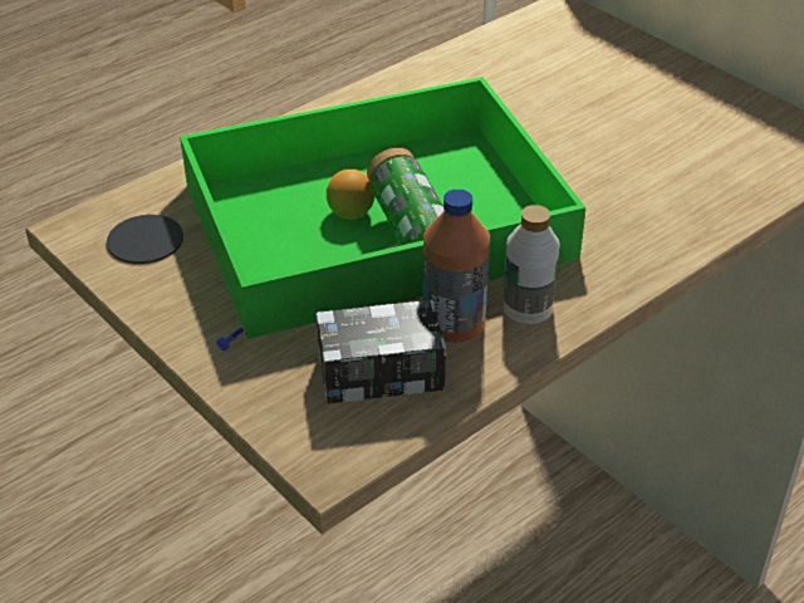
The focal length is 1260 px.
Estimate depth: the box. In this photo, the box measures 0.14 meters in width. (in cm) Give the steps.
Actual size = 14.0 cm (as stated)
Opposite edges: (319, 358), (444, 344)
Size in the image = sqrt((444 - 319)^2 + (358 - 344)^2) = 126 px
Depth = focal length * actual size / size in the image = 1260 * 14.0 / 126 = 140.0 cm
